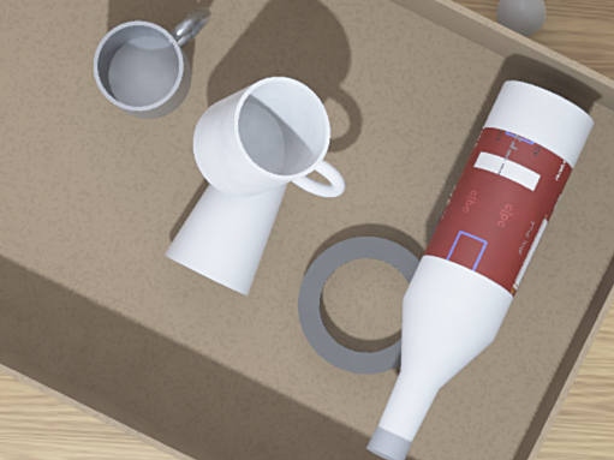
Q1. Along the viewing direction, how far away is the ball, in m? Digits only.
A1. 2.4

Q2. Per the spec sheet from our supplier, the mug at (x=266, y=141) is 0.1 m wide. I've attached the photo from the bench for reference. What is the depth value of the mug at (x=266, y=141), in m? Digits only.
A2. 2.2

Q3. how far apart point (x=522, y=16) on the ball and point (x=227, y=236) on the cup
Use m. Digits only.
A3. 0.3

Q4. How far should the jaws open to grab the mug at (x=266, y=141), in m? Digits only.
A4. 0.1

